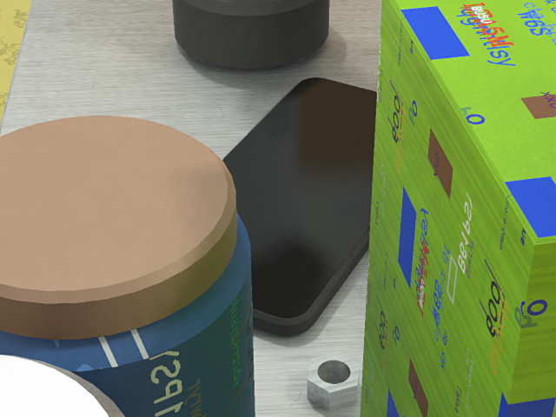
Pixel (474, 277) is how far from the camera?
about 21.5cm
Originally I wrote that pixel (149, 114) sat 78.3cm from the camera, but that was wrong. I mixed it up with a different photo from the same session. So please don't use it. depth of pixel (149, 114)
about 50.5cm
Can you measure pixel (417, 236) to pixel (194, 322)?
about 5.9cm
